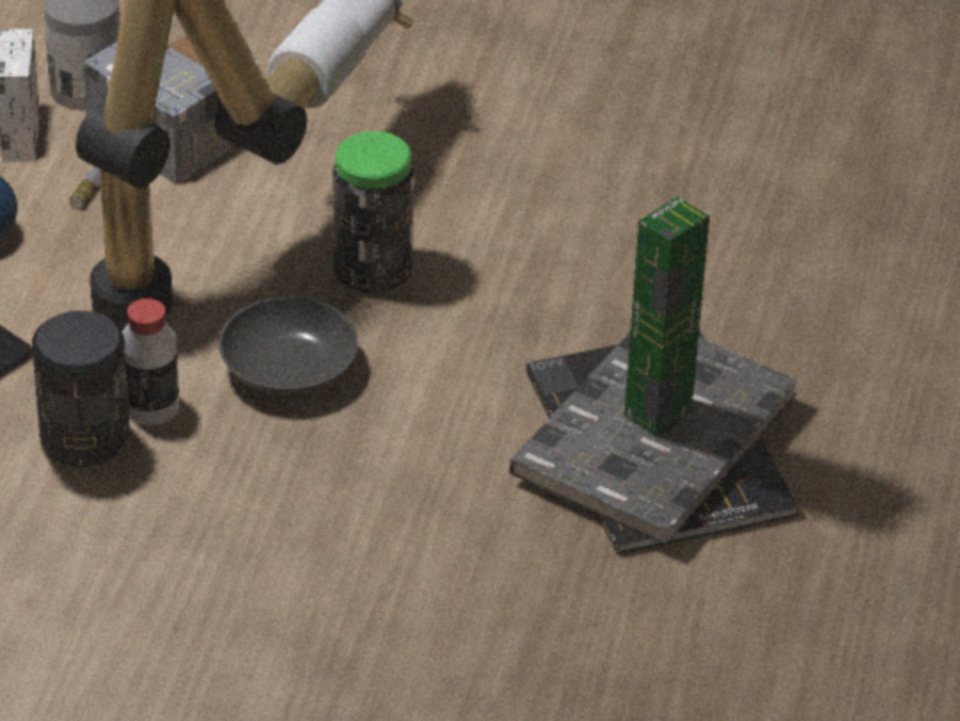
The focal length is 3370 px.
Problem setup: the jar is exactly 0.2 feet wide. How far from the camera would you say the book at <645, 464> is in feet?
8.2 feet
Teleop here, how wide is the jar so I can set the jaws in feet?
0.2 feet
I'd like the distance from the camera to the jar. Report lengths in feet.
8.6 feet
